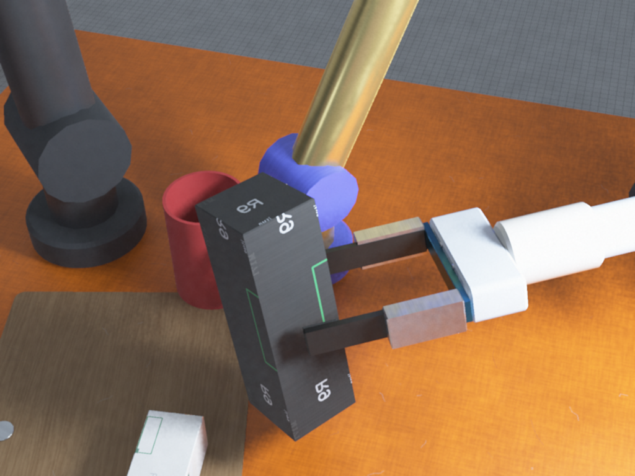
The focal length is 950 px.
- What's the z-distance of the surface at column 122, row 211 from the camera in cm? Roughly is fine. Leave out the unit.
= 99
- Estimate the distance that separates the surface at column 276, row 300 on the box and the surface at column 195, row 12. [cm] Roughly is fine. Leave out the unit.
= 211
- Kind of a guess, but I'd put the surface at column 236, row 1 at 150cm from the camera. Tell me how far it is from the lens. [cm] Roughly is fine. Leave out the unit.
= 271
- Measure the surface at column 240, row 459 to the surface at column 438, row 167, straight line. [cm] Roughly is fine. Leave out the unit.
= 44
